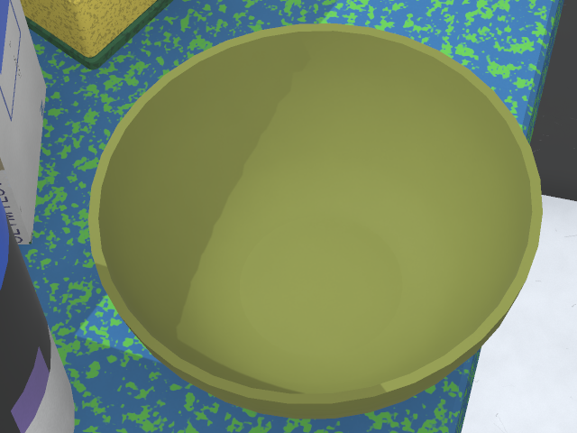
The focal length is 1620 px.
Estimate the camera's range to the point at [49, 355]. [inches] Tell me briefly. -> About 18 in.
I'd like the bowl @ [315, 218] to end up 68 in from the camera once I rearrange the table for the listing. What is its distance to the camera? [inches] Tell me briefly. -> The depth is 21 in.
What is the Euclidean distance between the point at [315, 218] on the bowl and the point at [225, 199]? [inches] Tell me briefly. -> About 1 in, straight-line.
